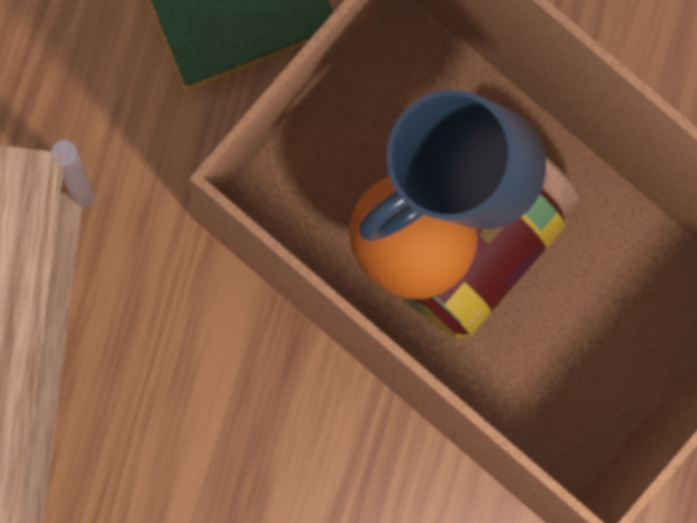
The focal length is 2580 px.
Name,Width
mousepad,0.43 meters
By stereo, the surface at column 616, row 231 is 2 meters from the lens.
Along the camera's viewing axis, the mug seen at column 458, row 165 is 1.81 meters out.
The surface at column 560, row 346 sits 1.99 meters from the camera.
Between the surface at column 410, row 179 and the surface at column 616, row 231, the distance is 0.29 meters.
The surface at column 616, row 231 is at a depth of 2 meters.
